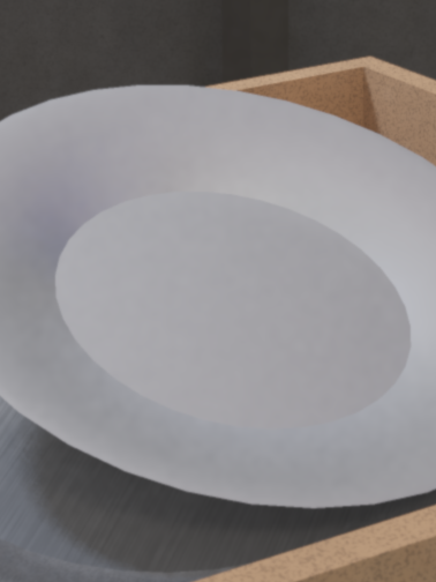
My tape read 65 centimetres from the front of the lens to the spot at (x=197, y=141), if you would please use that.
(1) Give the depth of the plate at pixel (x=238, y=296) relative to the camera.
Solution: 60 centimetres
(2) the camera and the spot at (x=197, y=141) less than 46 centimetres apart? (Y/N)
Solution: N
